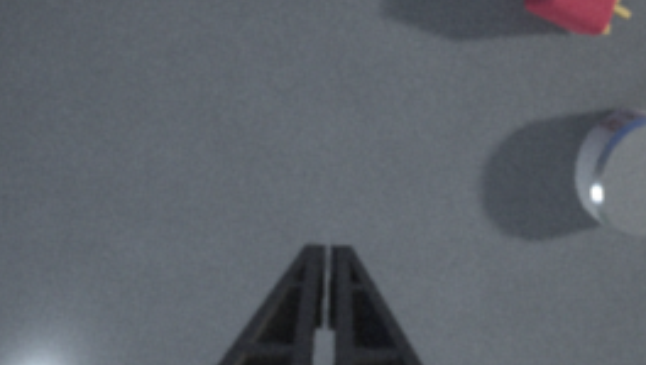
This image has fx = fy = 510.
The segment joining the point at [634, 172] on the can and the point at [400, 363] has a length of 28 cm.
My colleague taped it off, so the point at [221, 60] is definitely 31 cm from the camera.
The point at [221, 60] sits 31 cm from the camera.
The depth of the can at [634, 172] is 29 cm.
